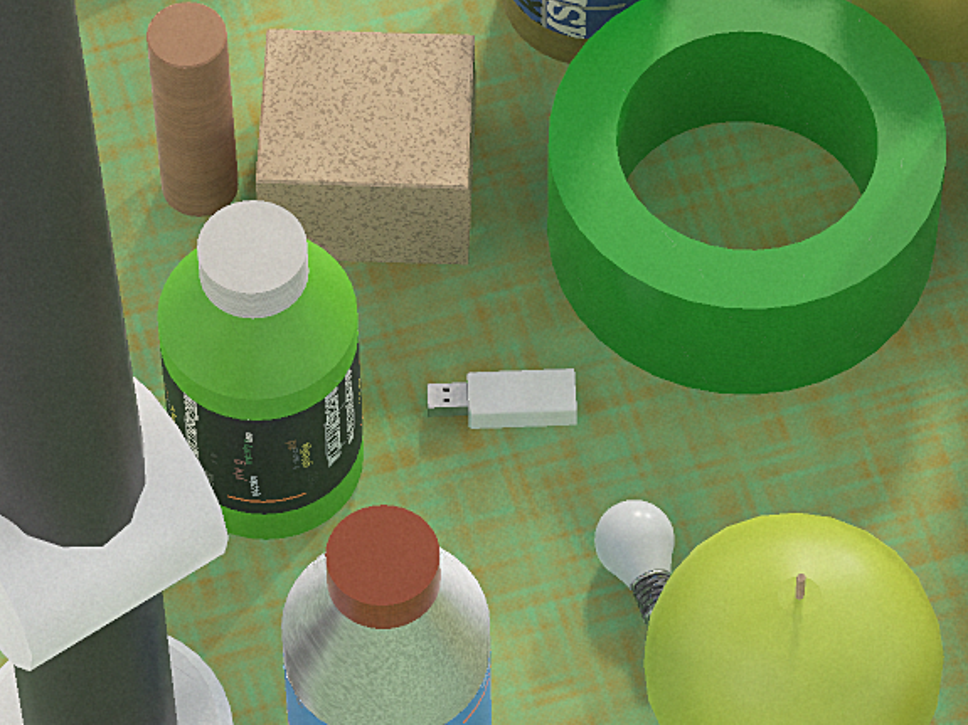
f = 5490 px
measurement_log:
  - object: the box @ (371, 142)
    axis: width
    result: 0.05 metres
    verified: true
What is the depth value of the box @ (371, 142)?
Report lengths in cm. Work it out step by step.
Real span ≈ 5.0 cm, as given
Opposite edges: (260, 143), (472, 149)
Span in pixels = √((472 - 260)² + (149 - 143)²) = 212 px
Distance = focal length · real span / span in pixels = 5490 · 5.0 / 212 = 129.5 cm
